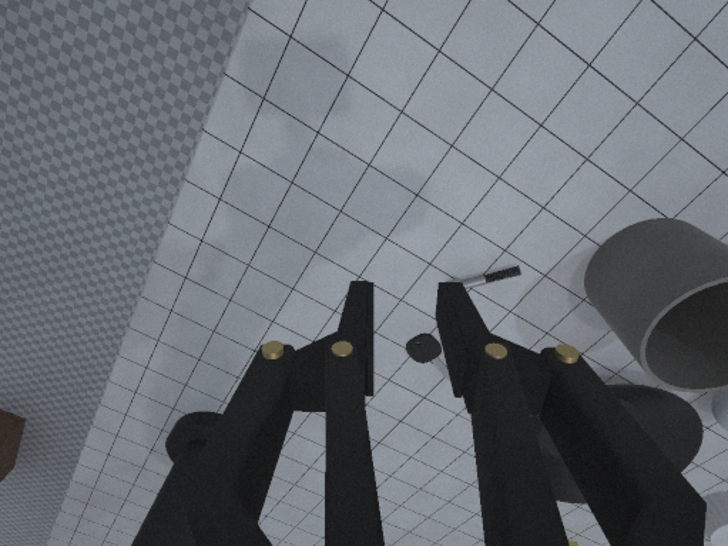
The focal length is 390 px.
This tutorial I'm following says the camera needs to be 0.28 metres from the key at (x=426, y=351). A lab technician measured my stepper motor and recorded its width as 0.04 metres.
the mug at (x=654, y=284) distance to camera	0.23 metres.
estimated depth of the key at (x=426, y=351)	0.35 metres.
